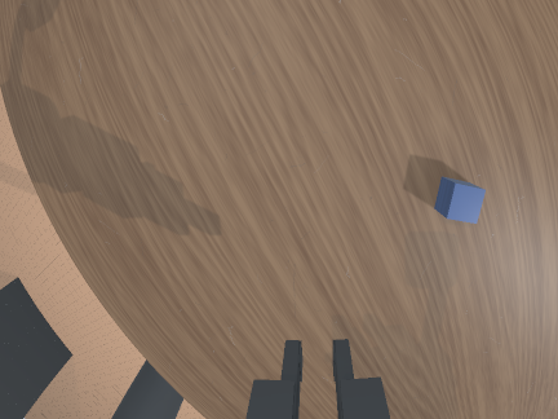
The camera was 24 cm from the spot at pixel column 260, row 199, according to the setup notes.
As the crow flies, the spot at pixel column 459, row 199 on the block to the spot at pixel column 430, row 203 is 3 cm.
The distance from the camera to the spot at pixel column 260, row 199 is 24 cm.
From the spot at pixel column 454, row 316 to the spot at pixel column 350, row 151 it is 19 cm.
